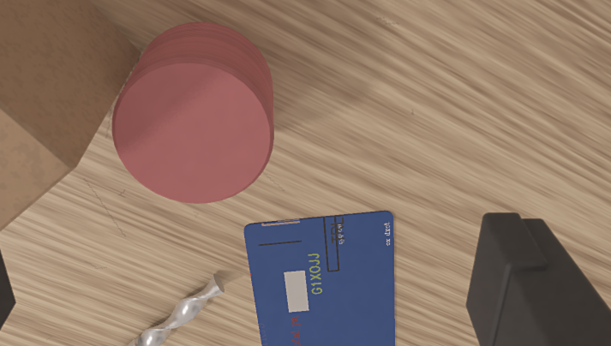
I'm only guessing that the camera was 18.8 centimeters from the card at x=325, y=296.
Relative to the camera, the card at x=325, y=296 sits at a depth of 23.4 centimeters.
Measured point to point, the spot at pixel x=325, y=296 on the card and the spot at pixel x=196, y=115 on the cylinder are 10.5 centimeters apart.
